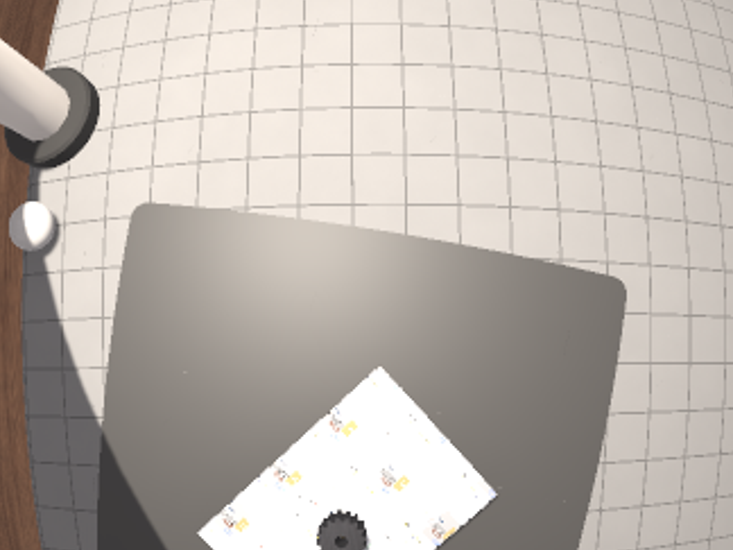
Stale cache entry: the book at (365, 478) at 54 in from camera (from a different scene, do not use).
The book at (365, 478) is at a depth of 14.4 in.
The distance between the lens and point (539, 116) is 16.2 in.
